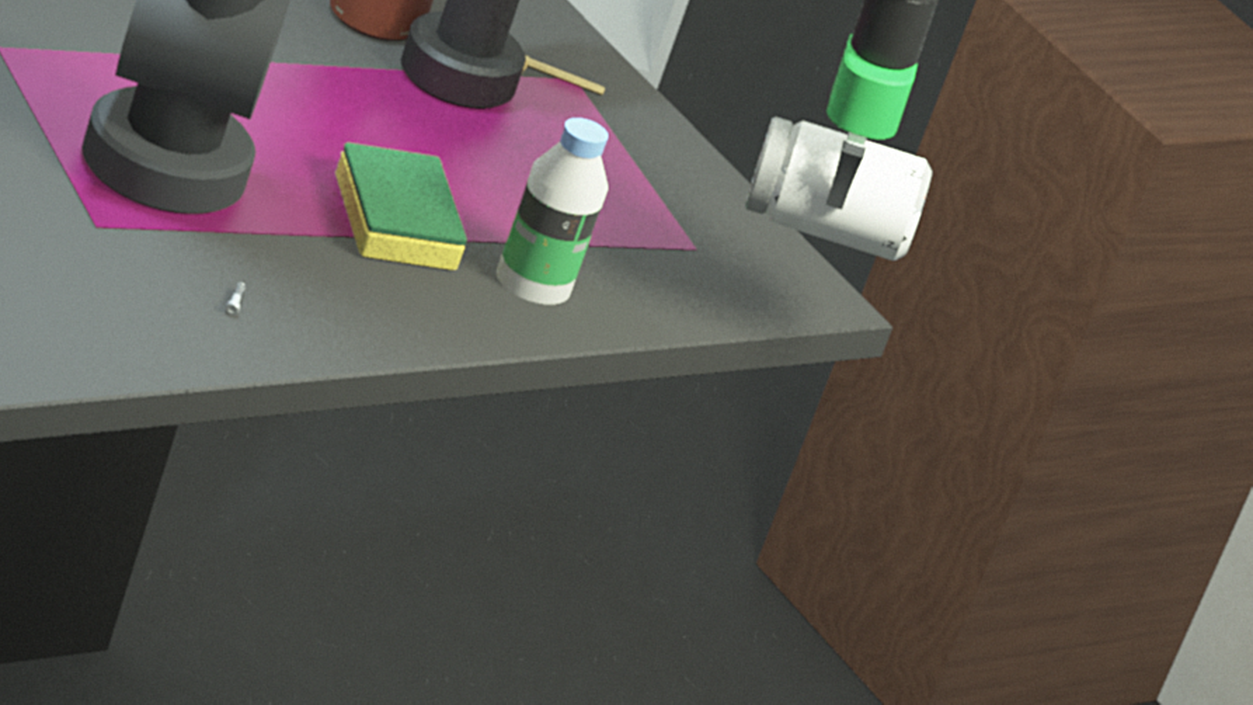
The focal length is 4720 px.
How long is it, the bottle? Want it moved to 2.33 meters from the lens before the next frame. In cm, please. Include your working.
Distance ≈ 321.3 cm
Opposite edges: (527, 298), (590, 120)
Apparent size = √((590 - 527)² + (298 - 120)²) = 189 px
Real size = distance · apparent size / focal length = 321.3 · 189 / 4720 = 12.9 cm
